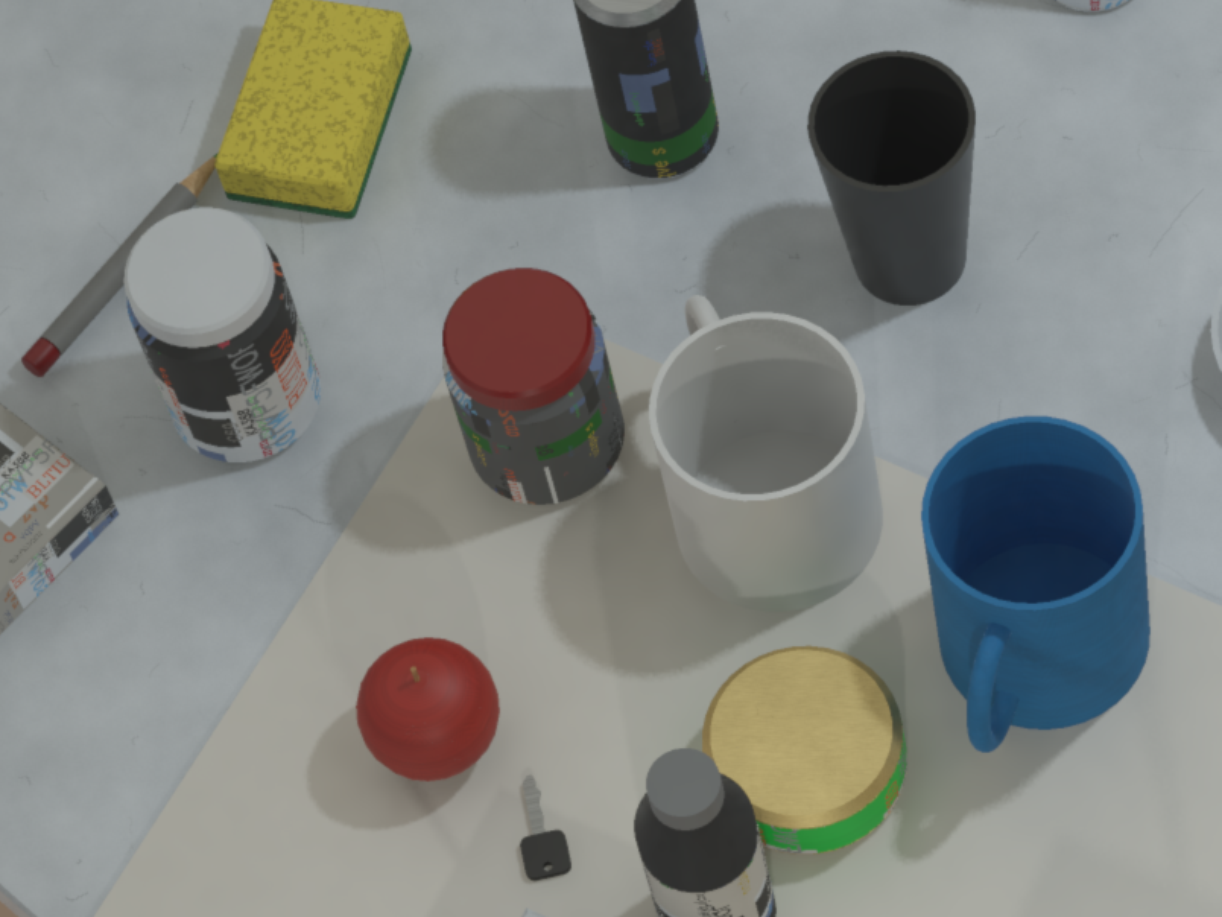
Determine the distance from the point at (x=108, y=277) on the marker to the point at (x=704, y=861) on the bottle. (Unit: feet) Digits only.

1.5

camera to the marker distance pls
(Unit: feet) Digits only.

7.1

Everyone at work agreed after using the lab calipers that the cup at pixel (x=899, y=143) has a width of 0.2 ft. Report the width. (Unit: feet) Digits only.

0.2

